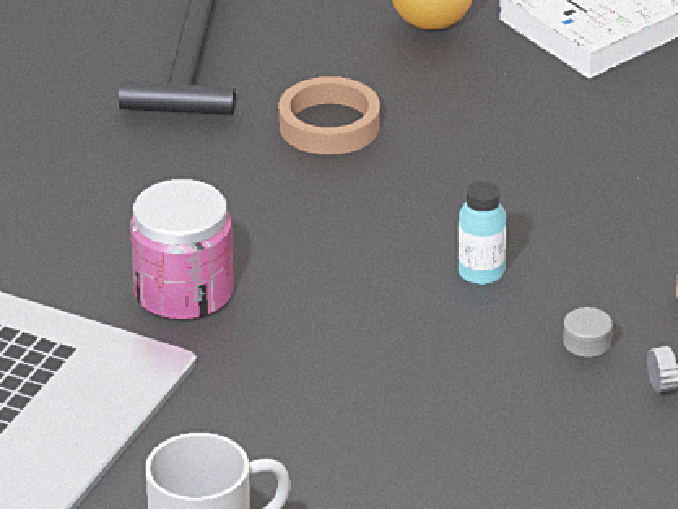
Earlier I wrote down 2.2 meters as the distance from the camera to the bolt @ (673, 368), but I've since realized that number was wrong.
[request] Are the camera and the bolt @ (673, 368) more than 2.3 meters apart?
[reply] yes
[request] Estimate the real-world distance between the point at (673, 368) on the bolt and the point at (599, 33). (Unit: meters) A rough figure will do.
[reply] roughly 0.5 meters
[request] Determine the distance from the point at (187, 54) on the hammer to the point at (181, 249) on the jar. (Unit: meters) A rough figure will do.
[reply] roughly 0.4 meters
